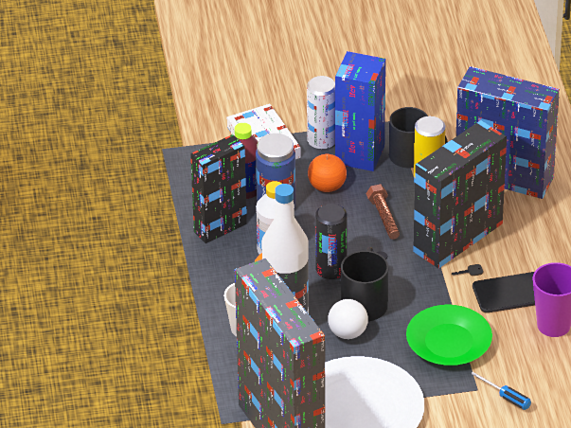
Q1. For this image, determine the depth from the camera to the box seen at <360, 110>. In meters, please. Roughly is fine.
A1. approx. 5.5 m

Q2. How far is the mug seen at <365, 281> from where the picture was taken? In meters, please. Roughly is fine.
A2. approx. 5.3 m

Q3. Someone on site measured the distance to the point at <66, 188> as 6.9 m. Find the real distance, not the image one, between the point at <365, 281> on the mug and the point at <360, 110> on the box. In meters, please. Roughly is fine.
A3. approx. 0.3 m

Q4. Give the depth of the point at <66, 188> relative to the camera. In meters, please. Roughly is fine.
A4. 6.9 m

